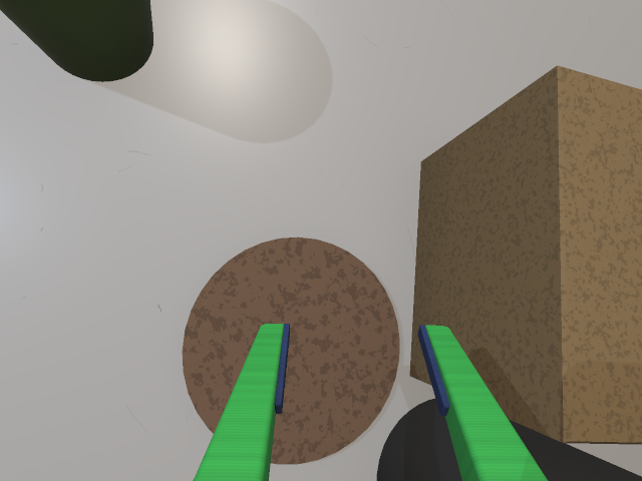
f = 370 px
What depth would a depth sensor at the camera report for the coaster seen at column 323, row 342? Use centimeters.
17.7 centimetres
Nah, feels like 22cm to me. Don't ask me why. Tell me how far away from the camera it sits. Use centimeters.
17.7 centimetres
